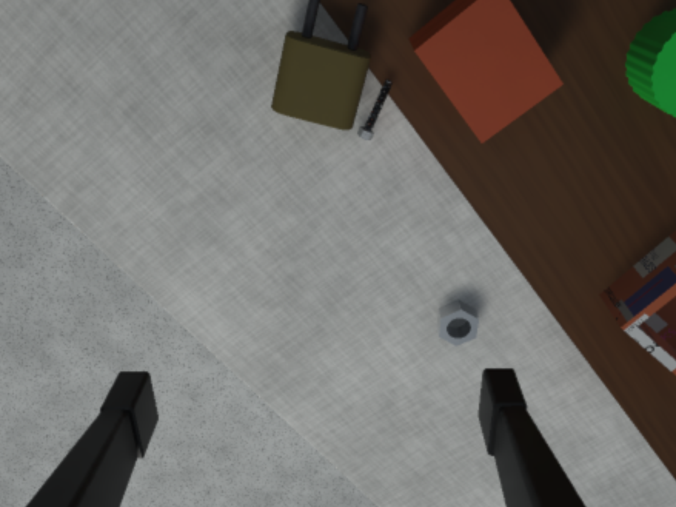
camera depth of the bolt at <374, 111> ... 281 mm
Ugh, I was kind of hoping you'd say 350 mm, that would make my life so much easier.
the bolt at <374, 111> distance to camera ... 281 mm
